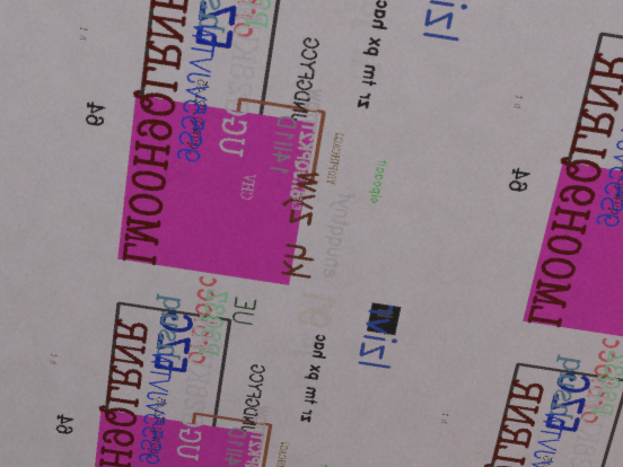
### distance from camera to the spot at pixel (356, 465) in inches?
About 16.4 inches.

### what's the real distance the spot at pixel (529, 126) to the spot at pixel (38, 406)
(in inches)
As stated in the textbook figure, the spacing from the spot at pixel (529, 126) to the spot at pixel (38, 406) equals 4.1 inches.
4.1 inches.

